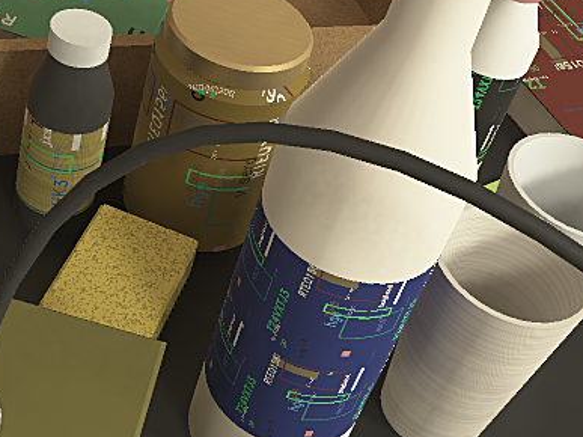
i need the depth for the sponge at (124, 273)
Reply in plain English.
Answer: The sponge at (124, 273) is at a depth of 56.8 cm.
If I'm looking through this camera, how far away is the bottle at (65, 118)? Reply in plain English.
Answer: The range from the camera to the bottle at (65, 118) is 56 cm.
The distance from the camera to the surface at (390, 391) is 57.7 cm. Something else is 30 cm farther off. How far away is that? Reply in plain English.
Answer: Going by the figure you gave, it's 87.7 cm.
